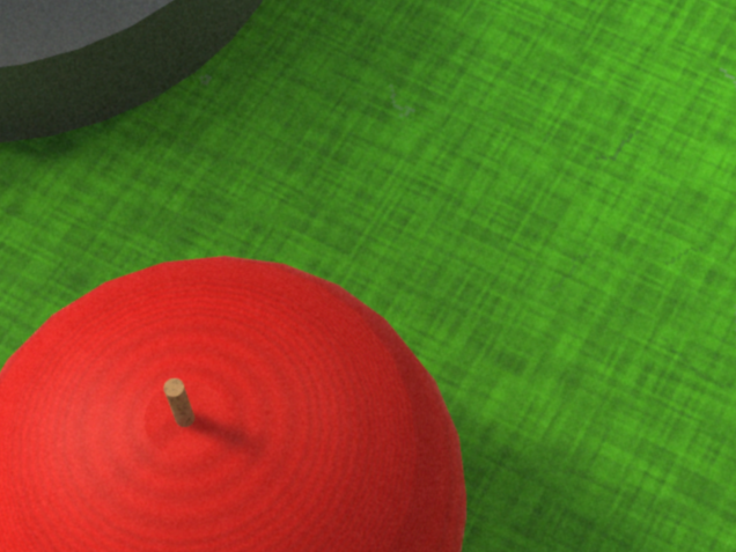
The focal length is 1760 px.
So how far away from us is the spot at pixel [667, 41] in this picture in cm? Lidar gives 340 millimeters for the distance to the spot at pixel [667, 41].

34

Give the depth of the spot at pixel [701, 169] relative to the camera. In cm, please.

32.7

